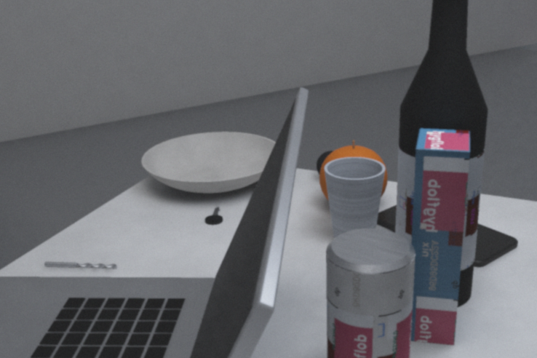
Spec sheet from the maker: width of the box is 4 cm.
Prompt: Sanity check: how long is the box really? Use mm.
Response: 185 mm.

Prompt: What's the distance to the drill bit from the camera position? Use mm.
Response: 748 mm.

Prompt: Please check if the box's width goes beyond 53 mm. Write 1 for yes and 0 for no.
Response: 0

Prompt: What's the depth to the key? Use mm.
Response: 848 mm.

